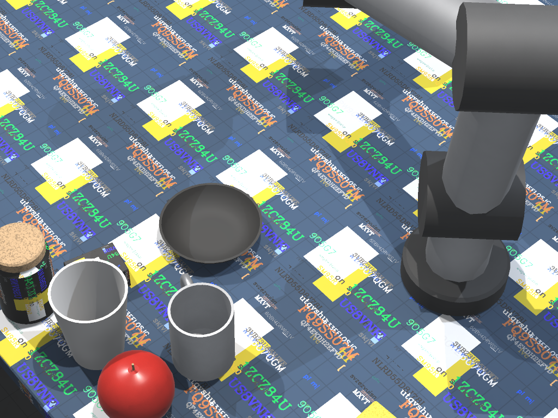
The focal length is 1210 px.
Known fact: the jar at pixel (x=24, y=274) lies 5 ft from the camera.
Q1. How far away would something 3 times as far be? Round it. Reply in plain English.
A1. That comes to 15 ft.

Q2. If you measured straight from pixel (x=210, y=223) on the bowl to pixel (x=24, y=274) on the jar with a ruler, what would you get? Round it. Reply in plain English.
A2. It comes to 1 ft.

